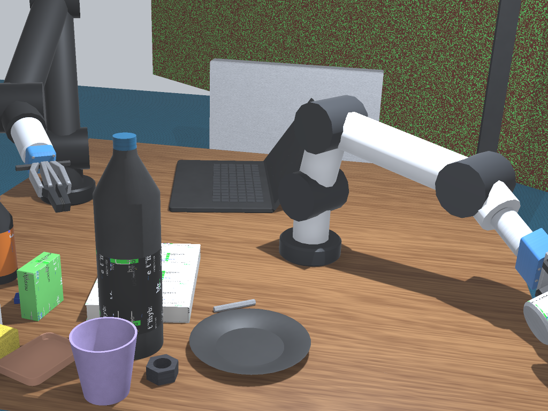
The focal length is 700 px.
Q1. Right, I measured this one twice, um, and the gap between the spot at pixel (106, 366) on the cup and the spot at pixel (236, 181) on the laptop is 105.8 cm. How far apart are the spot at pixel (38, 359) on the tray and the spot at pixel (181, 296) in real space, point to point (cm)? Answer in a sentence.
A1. It comes to 29.1 cm.

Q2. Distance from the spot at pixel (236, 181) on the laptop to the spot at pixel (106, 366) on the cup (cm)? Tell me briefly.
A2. 105.8 cm, going by the figure you gave.

